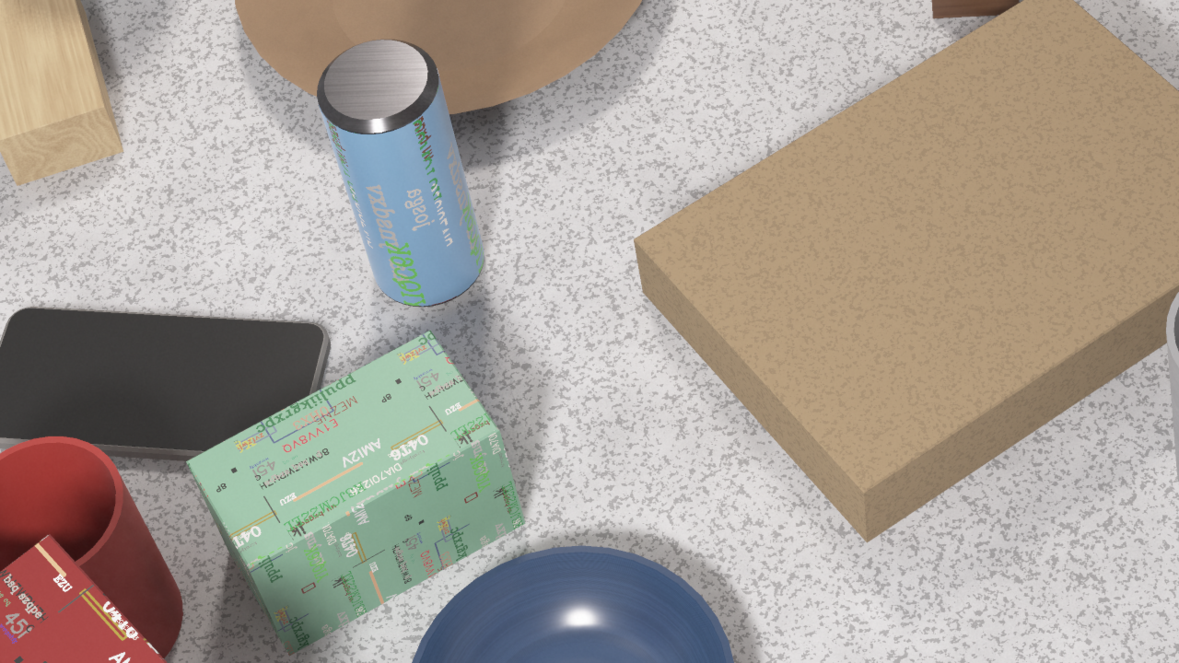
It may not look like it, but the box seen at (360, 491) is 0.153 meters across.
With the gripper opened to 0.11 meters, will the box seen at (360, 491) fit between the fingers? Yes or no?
No.

